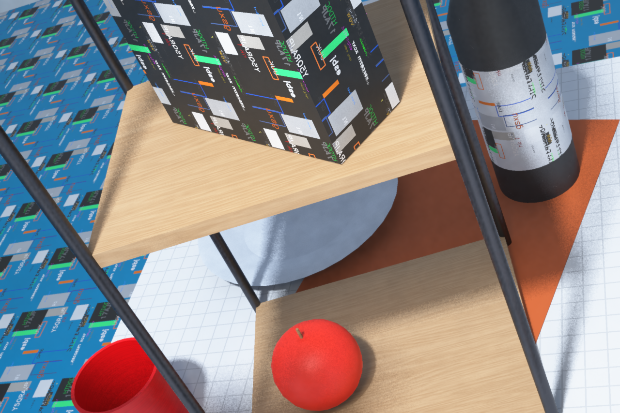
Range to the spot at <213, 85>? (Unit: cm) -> Roughly 58.9 cm
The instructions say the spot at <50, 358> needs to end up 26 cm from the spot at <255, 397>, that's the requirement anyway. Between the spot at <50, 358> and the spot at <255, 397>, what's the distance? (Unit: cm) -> Roughly 138.4 cm
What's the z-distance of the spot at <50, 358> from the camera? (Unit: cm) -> Roughly 206.8 cm
